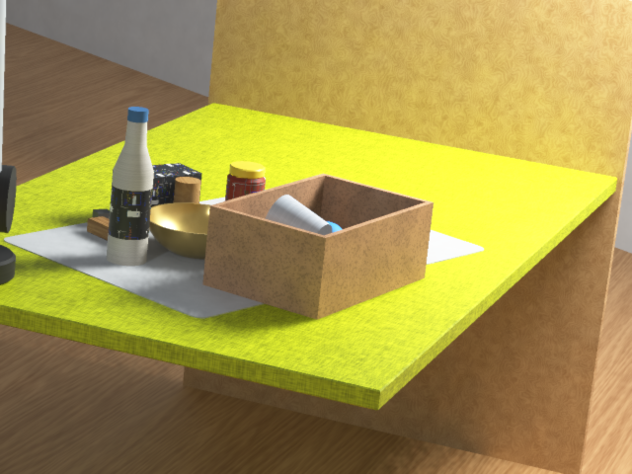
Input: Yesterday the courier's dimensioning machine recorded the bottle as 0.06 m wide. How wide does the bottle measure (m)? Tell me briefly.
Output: It's 0.06 m, as stated.
